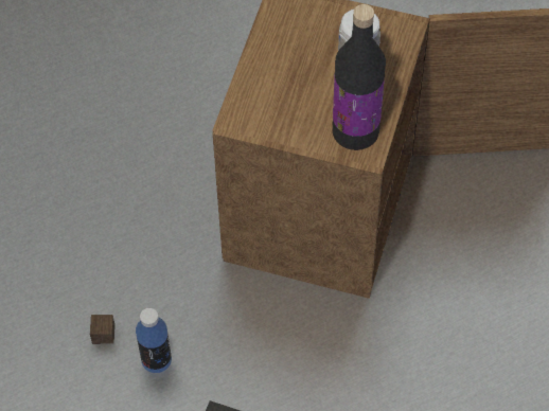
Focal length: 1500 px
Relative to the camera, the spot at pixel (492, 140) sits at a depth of 2.86 metres.
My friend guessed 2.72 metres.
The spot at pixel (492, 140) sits 2.86 metres from the camera.
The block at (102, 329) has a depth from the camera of 2.66 metres.
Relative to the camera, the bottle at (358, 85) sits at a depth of 2.25 metres.
